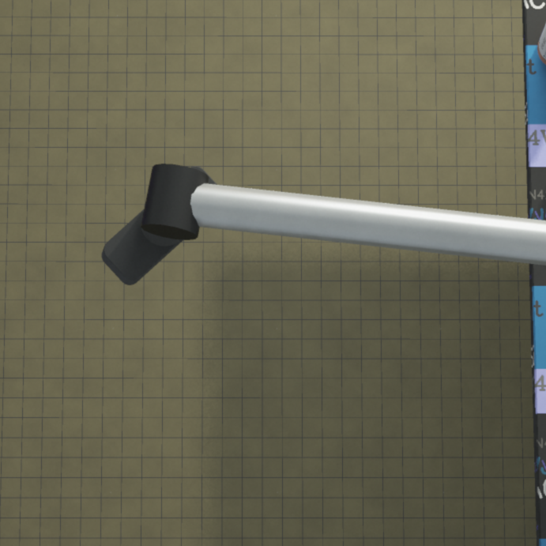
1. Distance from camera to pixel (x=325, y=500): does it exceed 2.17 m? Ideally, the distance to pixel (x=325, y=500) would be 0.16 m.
Yep
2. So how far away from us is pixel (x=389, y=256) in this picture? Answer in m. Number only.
3.73
